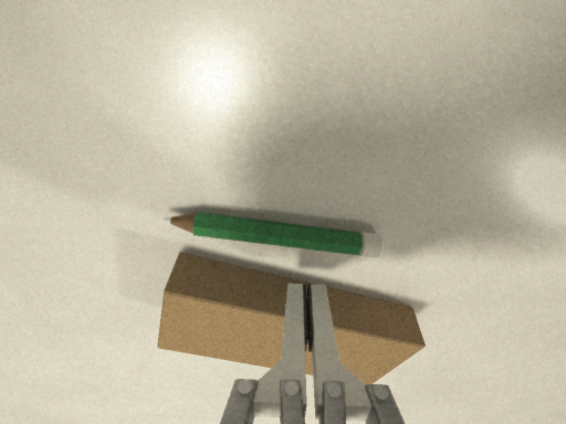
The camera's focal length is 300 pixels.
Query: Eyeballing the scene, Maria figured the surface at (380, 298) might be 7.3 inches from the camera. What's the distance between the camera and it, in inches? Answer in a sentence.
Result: The surface at (380, 298) sits about 6.6 inches away.
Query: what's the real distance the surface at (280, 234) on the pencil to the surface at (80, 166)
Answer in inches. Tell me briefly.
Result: Close to 3.3 inches.
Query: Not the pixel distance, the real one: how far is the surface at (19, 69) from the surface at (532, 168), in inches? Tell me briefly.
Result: Looks like 7 inches.
